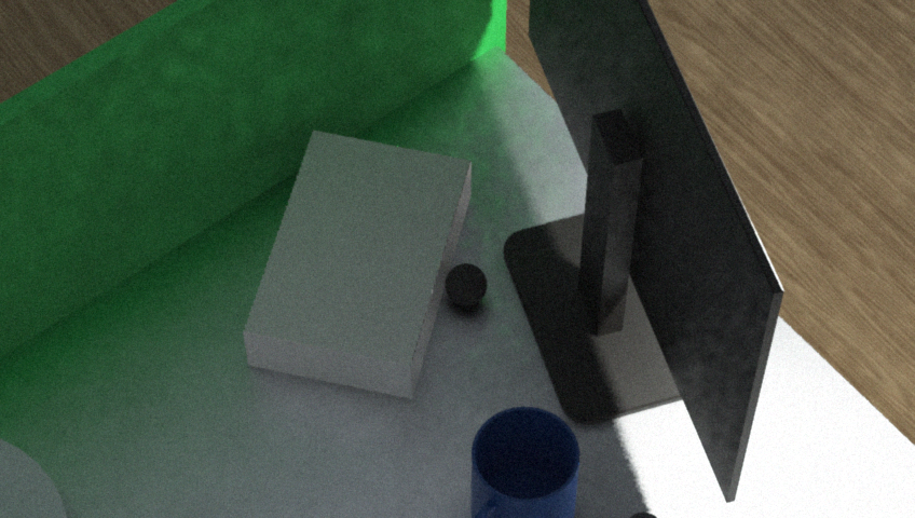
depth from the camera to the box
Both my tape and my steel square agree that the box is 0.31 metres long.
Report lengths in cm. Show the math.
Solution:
Actual size ≈ 31.0 cm (as stated)
Opposite edges: (323, 380), (390, 146)
Size in the image = √((390 − 323)² + (380 − 146)²) = 243 px
Focal length ≈ 2120 px
Depth = focal length × actual size ÷ size in the image = 2120 × 31.0 ÷ 243 = 270.5 cm
